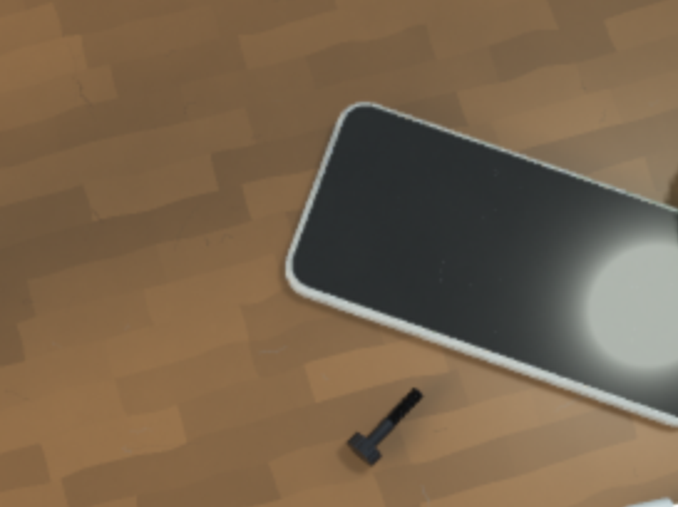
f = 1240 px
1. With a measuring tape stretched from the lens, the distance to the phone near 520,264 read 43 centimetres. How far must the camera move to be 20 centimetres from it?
That comes to 23 centimetres.
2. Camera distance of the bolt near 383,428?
41.1 centimetres from the camera.
